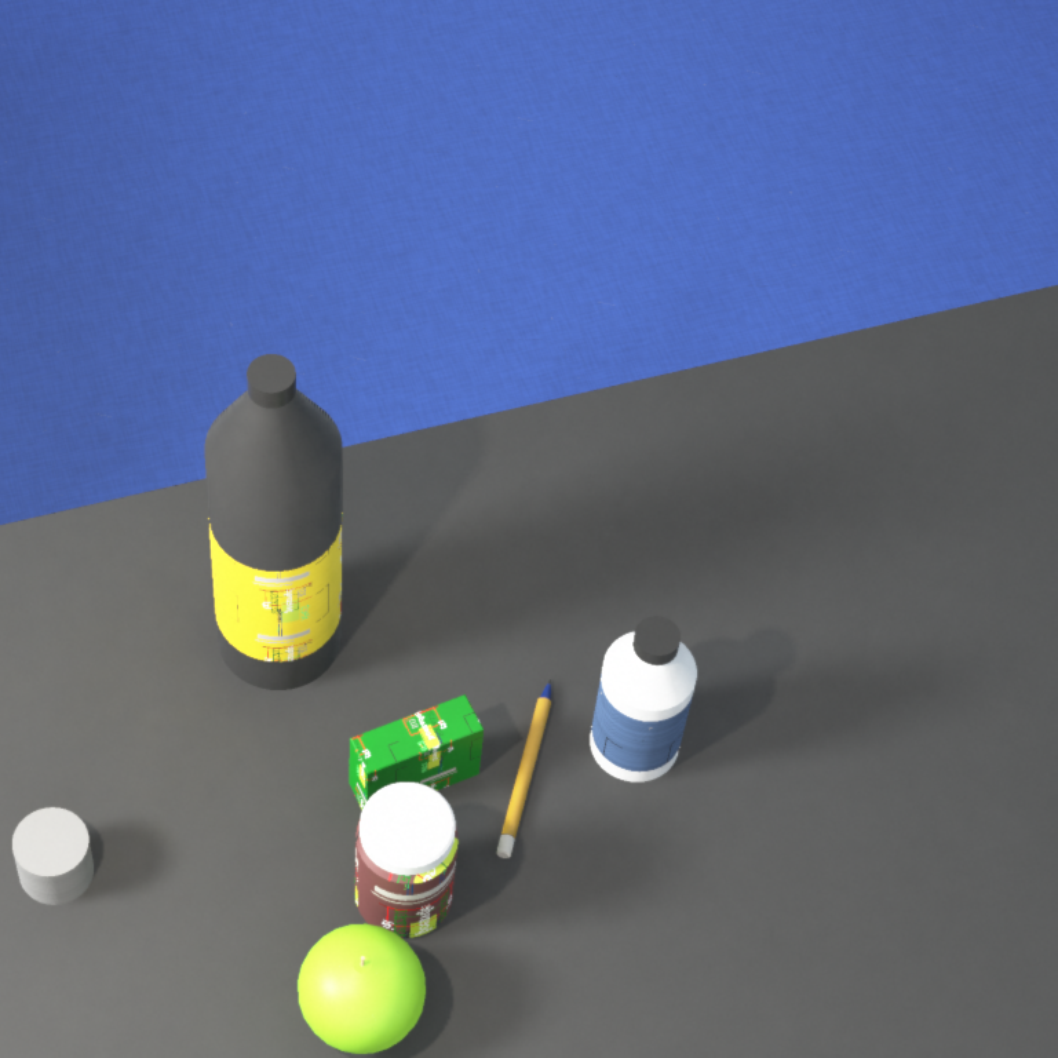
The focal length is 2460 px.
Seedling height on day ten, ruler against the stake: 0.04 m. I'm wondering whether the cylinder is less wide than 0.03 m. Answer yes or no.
no

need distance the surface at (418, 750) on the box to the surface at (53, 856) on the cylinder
About 0.25 m apart.

